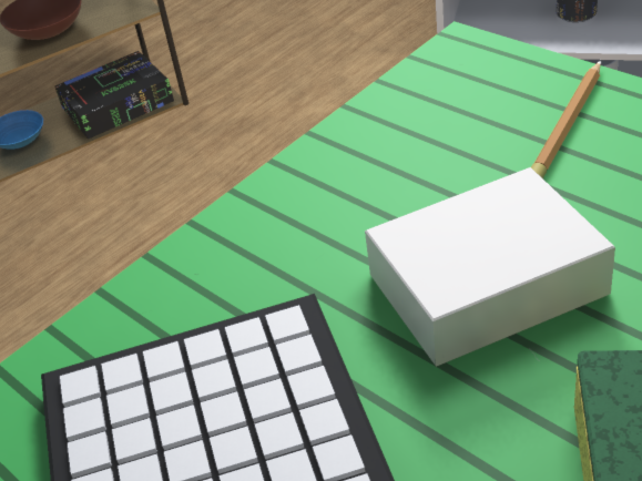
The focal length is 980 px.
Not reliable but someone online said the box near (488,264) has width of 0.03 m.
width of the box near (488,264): 0.09 m.
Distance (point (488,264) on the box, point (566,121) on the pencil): 0.14 m.
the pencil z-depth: 0.53 m.
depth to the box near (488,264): 0.42 m.
